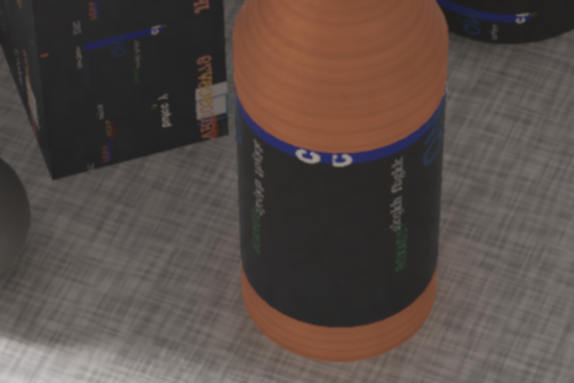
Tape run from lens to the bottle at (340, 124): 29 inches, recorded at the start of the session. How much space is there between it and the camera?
29 inches.

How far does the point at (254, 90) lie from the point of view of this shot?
29.3 inches.

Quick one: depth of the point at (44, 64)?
32.5 inches.

